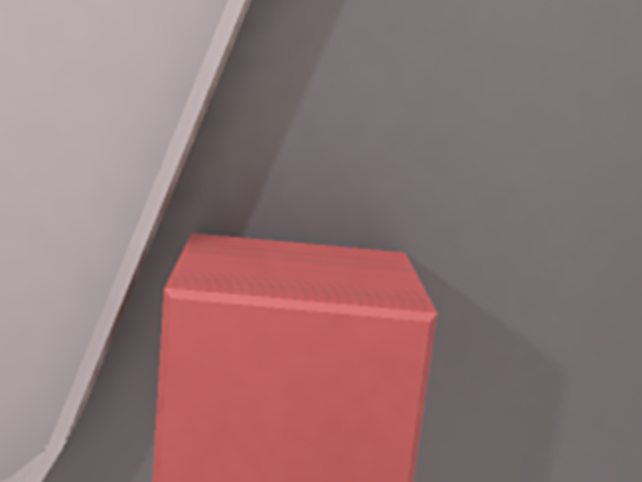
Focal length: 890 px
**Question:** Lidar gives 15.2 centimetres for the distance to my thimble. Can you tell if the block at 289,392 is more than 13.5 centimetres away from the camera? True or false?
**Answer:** True.

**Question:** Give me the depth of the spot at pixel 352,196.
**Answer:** 21.4 centimetres.

